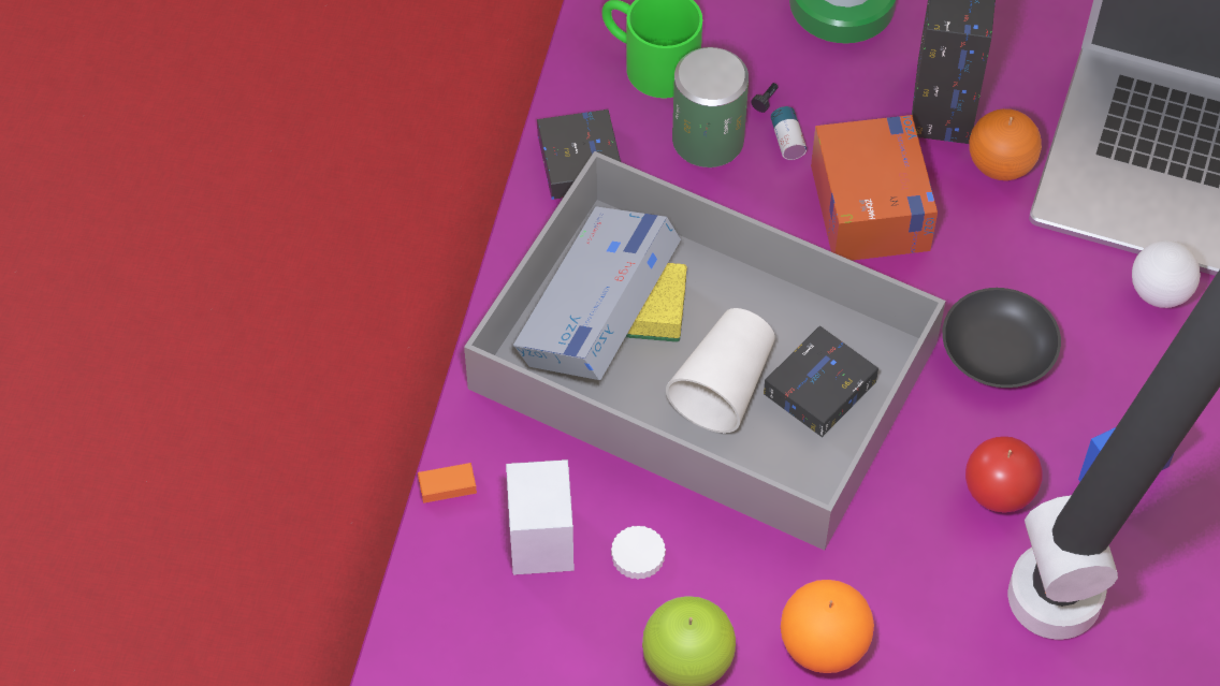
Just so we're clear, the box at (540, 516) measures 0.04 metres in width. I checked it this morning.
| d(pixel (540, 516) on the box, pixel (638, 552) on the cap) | 0.08 metres |
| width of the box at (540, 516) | 0.04 metres |
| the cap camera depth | 1.66 metres |
